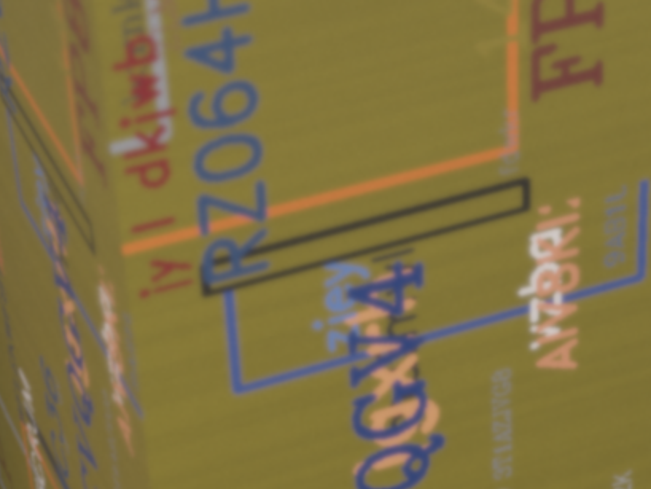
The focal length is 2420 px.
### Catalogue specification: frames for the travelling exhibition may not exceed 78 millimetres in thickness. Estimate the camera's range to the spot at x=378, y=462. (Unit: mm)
It's 227 millimetres away.

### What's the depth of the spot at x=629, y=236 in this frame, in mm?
Looks like 225 millimetres.

